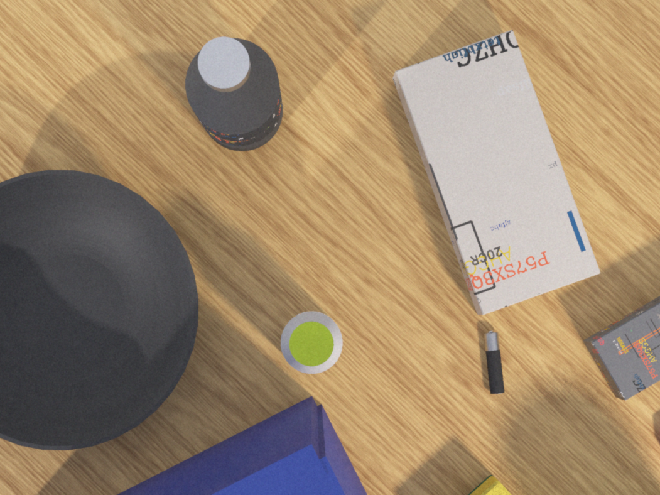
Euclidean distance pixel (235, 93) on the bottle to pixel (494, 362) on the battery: 31 cm
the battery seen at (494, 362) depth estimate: 111.6 cm
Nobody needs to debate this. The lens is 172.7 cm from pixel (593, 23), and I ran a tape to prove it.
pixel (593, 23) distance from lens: 172.7 cm
